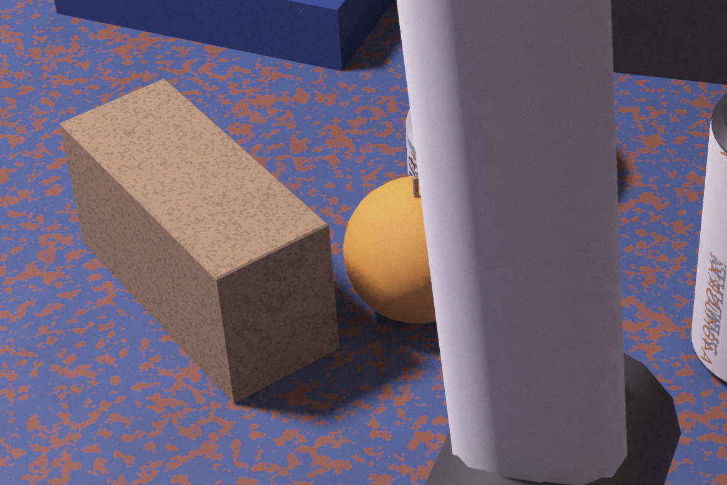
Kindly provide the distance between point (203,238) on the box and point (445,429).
Somewhere around 12.6 centimeters.
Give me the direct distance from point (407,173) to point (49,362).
My estimate is 19.9 centimeters.
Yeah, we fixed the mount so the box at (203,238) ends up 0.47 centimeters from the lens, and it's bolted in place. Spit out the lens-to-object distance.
That 0.47 centimeters doesn't fit this picture. I'd estimate 72.3 centimeters.
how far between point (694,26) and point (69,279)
Estimated: 33 centimeters.
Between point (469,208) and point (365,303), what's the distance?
roughly 32.1 centimeters
